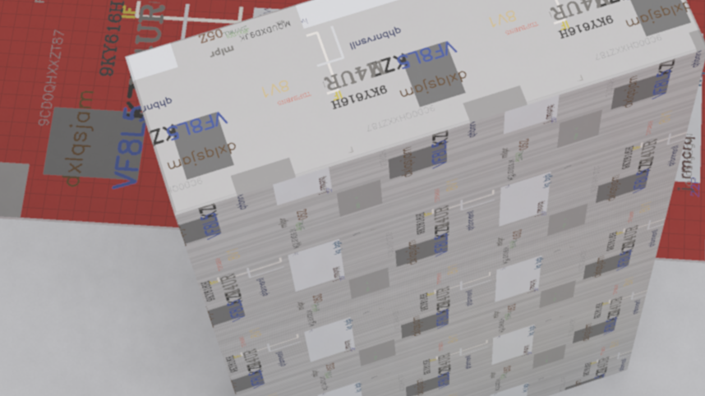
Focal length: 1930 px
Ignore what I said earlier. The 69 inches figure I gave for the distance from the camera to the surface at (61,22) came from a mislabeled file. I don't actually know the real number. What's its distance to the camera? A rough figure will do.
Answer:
77 inches.
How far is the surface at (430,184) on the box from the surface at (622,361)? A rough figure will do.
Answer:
11 inches.
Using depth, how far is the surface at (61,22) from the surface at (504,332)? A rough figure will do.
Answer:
48 inches.
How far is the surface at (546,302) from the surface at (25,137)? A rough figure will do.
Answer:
47 inches.
